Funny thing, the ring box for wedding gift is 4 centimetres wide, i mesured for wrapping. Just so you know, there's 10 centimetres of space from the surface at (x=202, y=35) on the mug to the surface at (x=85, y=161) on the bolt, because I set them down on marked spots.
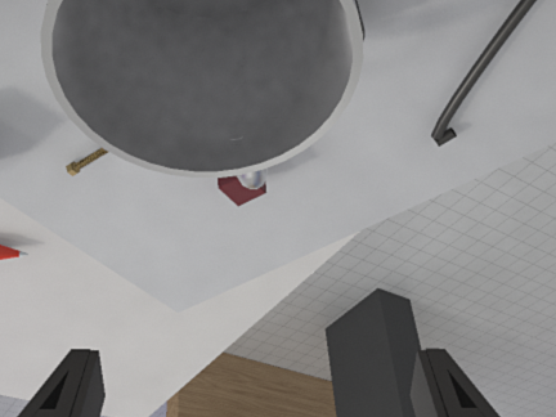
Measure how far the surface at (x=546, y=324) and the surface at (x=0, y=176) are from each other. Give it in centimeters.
215

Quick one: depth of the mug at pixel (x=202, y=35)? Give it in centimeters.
27

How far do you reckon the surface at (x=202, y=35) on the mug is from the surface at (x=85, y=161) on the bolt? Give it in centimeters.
10

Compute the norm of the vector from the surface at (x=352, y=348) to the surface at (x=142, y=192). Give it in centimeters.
171

